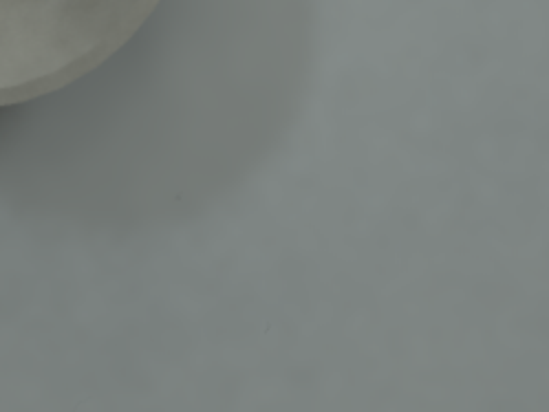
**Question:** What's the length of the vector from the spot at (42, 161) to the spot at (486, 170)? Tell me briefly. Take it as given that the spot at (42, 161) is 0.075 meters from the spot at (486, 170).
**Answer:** Straight line: 0.075 meters.

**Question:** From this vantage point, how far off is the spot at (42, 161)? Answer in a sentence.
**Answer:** That's 0.09 meters.

